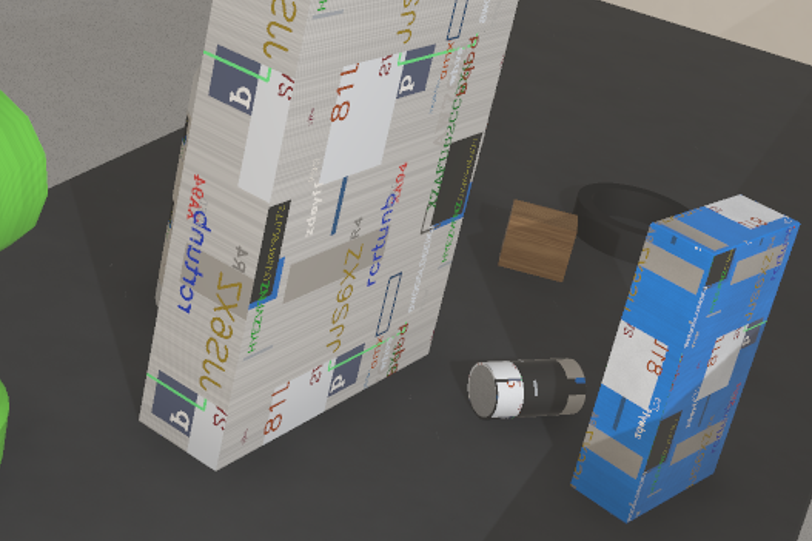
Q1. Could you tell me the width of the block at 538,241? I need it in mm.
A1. 47

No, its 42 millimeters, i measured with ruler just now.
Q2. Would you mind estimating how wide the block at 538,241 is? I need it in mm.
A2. 42

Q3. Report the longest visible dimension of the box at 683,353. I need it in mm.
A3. 162

